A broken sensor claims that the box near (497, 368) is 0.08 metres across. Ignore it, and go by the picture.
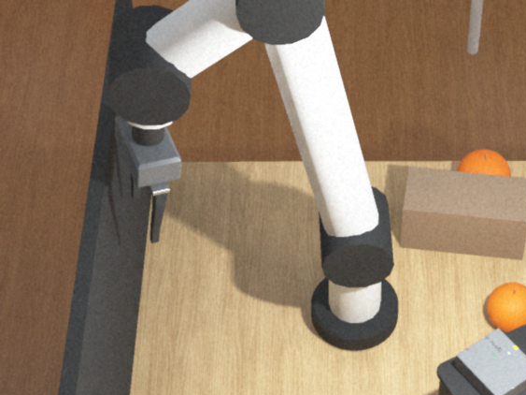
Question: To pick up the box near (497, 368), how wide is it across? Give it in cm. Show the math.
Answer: Depth ≈ 180.6 cm
Opposite edges: (474, 344), (520, 392)
Apparent size = √((520 − 474)² + (392 − 344)²) = 66 px
Focal length ≈ 1410 px
True size = depth × apparent size / focal length = 180.6 × 66 / 1410 = 8.5 cm
